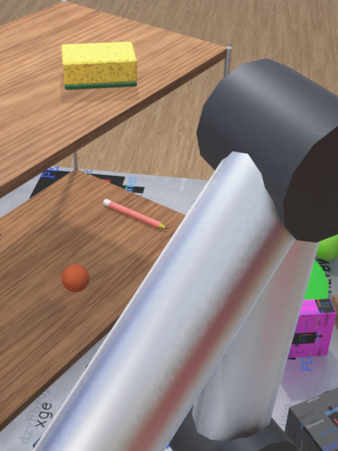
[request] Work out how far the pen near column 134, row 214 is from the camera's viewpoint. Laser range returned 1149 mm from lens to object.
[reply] 1149 mm
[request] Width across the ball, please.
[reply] 38 mm
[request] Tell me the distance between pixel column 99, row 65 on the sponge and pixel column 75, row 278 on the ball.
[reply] 308 mm
